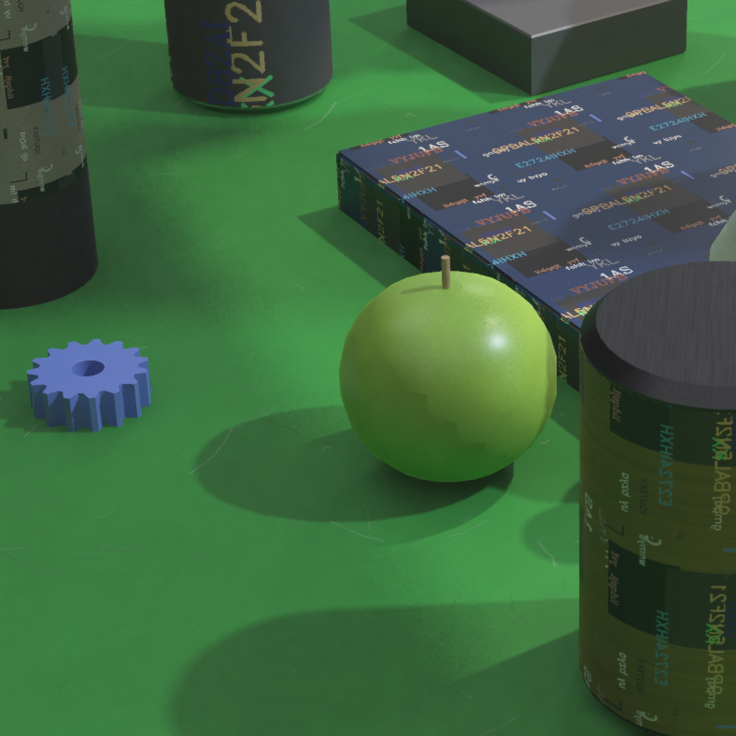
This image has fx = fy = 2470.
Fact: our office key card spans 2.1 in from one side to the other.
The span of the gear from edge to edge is 1.5 in.
